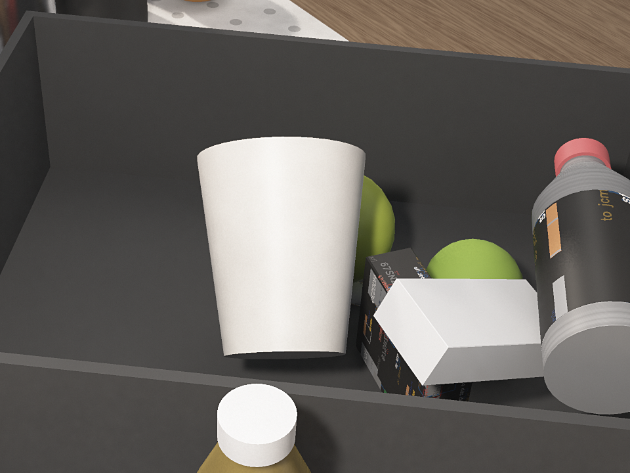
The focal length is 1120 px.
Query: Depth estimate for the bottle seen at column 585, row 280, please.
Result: approximately 0.518 metres
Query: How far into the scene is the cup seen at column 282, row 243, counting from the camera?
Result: approximately 0.56 metres
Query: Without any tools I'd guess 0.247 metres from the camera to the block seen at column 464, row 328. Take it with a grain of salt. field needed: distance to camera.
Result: approximately 0.527 metres
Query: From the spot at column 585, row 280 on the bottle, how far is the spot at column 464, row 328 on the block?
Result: approximately 0.06 metres
